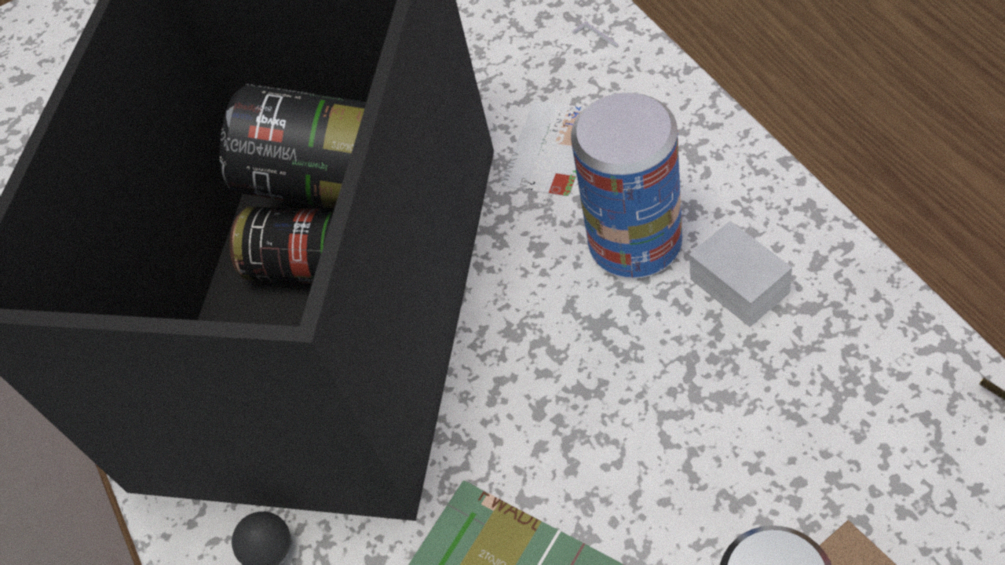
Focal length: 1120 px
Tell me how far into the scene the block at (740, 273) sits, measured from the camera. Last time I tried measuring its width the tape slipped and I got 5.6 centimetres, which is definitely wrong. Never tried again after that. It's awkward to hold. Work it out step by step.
True span ~ 6.2 cm
Edges: (702, 242), (777, 302)
Span in pixels = sqrt((777 - 702)**2 + (302 - 242)**2) = 96 px
Depth = focal length * true span / span in pixels = 1120 * 6.2 / 96 = 72.3 cm
